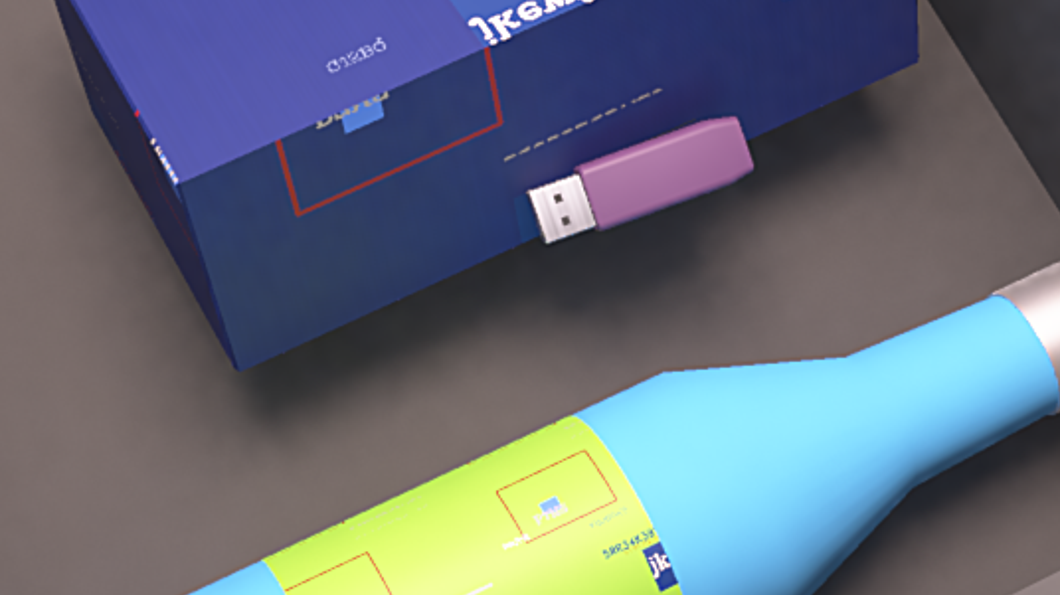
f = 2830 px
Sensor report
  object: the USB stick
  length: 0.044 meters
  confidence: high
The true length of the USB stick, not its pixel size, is 0.044 meters.
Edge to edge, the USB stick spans 0.013 meters.
